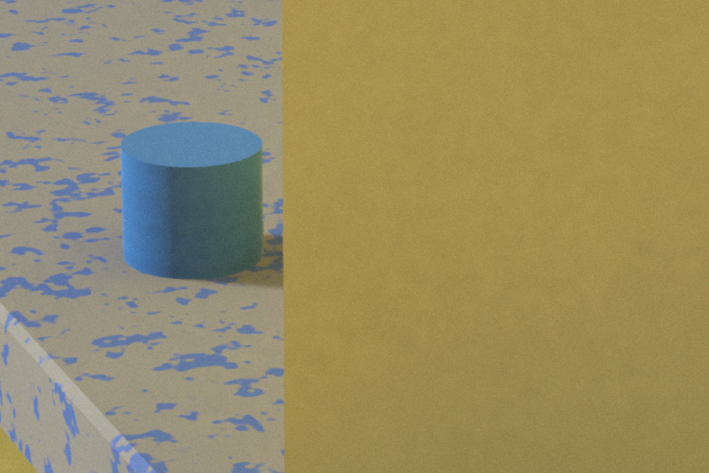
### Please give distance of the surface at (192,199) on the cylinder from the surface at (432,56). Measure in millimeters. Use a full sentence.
The 3D distance between the surface at (192,199) on the cylinder and the surface at (432,56) comes to 149 millimetres.

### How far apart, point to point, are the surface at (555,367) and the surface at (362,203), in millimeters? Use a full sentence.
In the real scene, the surface at (555,367) and the surface at (362,203) are separated by 45 millimetres, point to point.

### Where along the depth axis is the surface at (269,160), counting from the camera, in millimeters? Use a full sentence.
The surface at (269,160) sits 700 millimetres from the camera.

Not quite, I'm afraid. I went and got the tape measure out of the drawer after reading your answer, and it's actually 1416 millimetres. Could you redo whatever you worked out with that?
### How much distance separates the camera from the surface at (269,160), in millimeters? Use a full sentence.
The distance between the lens and the surface at (269,160) is 1416 millimetres.

